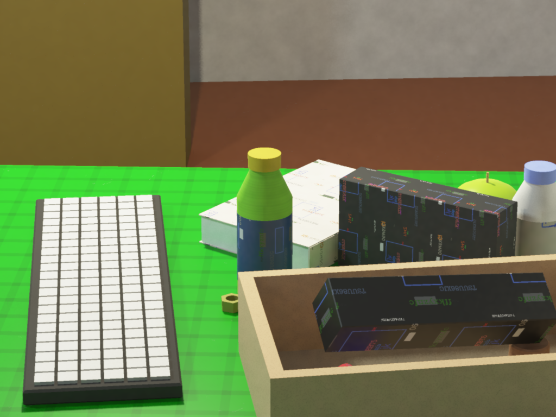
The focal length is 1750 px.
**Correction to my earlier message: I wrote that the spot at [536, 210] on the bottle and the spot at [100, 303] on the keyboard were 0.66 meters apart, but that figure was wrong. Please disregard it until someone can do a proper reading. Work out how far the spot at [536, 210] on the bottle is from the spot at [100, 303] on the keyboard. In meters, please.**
Approximately 0.41 meters

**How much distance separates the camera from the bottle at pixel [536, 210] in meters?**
Approximately 1.61 meters

